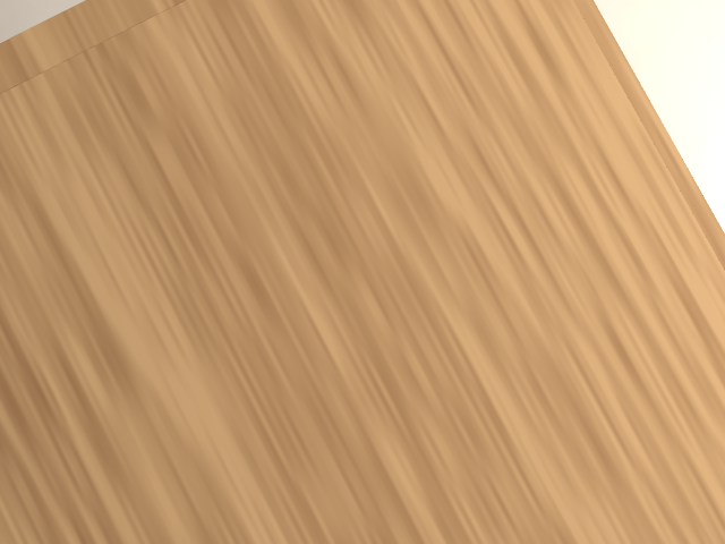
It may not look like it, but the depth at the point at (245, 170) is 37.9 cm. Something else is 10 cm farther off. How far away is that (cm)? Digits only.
47.9
